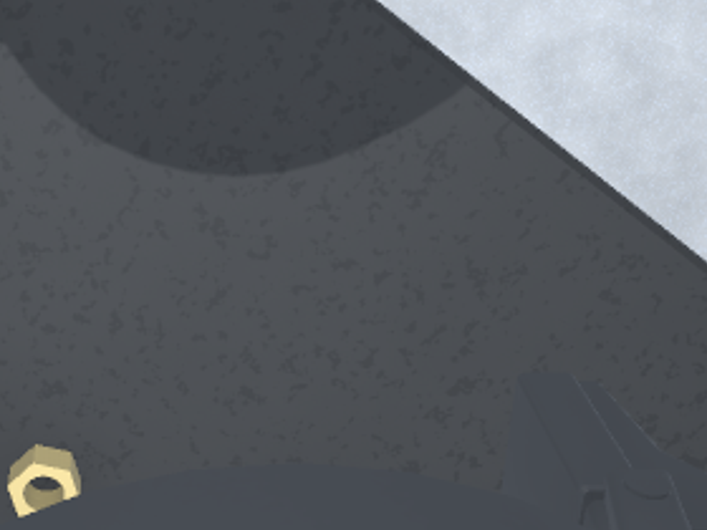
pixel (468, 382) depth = 366 mm
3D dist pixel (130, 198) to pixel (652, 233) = 150 mm
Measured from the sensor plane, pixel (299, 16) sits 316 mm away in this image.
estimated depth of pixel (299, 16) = 316 mm
